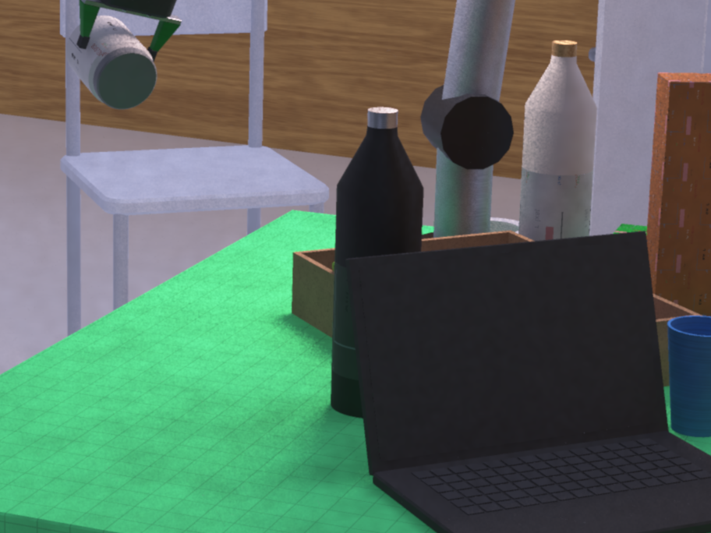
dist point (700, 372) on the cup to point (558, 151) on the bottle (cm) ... 53
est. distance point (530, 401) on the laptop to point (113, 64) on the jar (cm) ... 75
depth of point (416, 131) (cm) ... 628
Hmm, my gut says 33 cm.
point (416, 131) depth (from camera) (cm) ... 628
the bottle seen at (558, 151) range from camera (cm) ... 254
